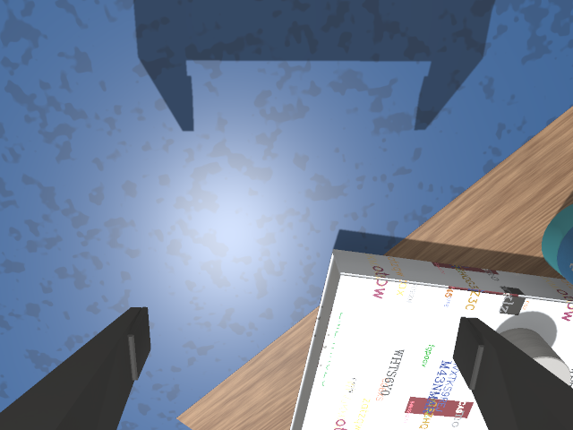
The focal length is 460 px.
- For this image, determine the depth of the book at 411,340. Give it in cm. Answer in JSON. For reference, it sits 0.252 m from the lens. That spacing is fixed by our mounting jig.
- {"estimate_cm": 25.2}
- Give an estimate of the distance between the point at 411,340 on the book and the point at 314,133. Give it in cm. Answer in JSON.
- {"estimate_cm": 12.4}
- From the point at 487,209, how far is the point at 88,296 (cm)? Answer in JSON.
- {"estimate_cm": 22.8}
